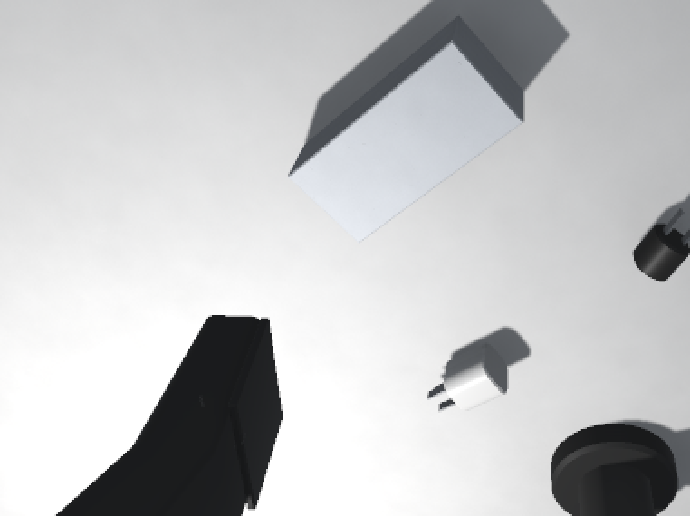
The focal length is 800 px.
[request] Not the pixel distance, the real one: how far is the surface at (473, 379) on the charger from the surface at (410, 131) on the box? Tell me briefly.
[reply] About 17.9 centimetres.
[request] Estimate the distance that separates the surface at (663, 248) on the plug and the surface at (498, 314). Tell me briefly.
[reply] They're about 11.9 centimetres apart.
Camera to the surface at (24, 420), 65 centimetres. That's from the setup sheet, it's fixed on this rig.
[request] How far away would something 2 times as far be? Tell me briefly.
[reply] That would be 130 centimetres.
